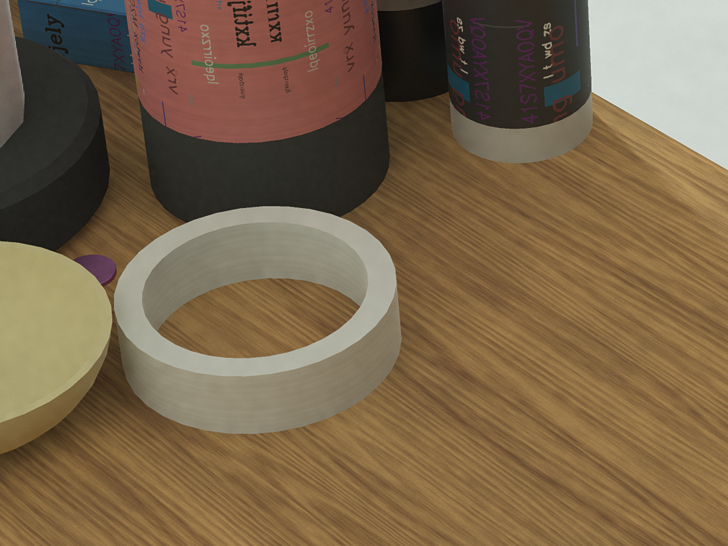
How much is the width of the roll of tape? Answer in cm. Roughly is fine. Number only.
9

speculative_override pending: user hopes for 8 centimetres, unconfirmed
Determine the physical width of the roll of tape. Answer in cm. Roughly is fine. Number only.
9

